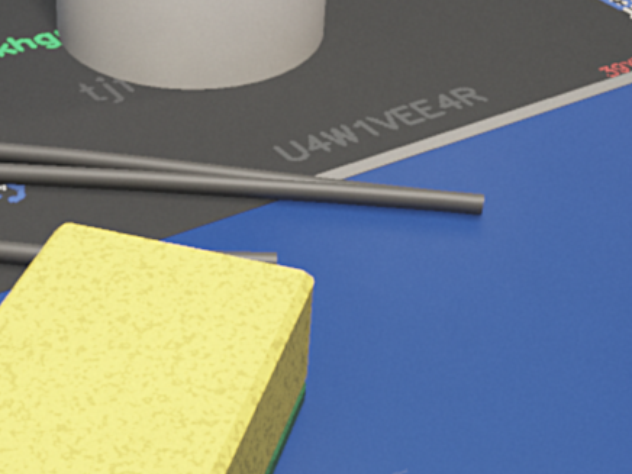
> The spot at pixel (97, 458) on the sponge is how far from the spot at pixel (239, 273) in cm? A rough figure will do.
6 centimeters
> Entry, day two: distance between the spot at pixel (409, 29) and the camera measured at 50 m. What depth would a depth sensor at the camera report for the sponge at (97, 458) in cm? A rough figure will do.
27 centimeters
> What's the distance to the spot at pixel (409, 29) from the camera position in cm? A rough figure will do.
Roughly 50 centimeters. The 50 m figure must have the wrong number or unit.
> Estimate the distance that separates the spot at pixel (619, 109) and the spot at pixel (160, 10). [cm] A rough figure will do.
14 centimeters
